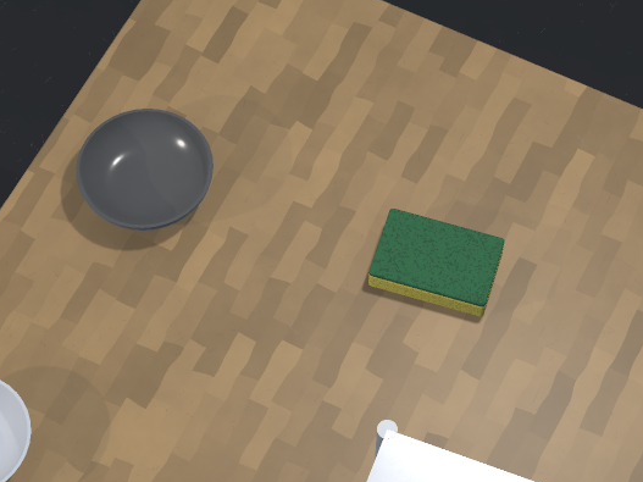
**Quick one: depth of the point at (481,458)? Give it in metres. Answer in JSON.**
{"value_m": 1.67}

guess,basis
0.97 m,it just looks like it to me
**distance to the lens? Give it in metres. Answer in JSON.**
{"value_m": 1.67}

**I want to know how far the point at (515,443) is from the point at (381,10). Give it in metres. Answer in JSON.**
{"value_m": 0.48}

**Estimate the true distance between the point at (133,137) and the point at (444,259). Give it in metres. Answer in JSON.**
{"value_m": 0.33}

